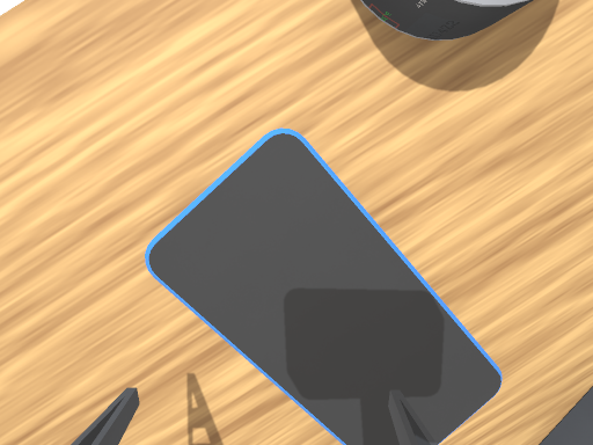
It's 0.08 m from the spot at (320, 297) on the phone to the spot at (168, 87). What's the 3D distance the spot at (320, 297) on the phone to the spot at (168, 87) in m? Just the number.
0.08
